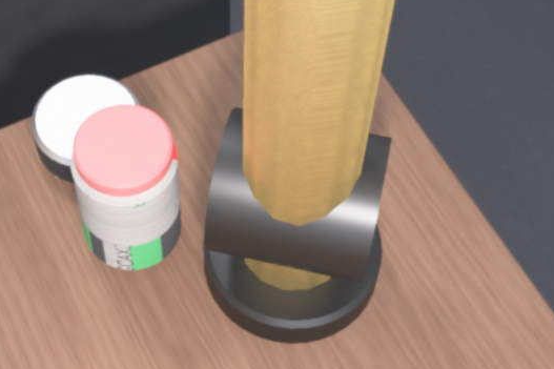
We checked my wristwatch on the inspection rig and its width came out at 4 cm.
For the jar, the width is 7 cm.
